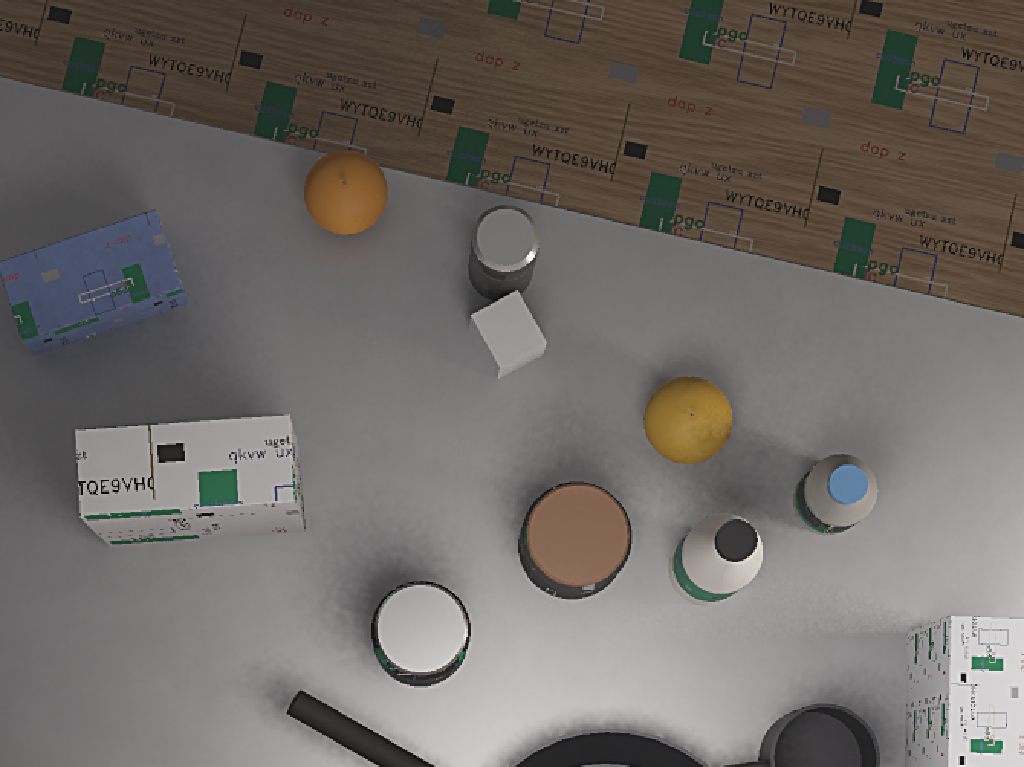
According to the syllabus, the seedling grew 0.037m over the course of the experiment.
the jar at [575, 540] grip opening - 0.09m
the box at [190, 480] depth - 2.14m
